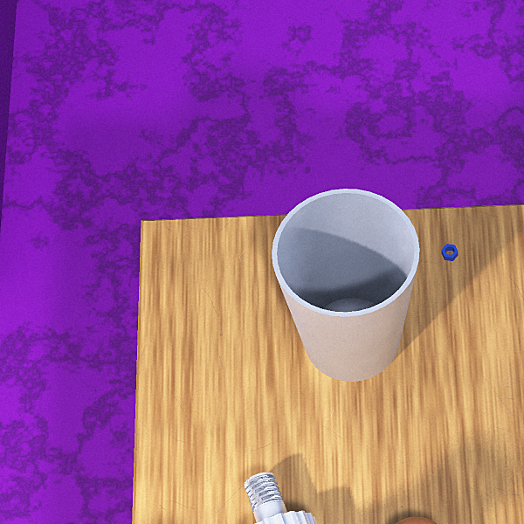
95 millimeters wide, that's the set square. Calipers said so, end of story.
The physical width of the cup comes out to 82 millimeters.
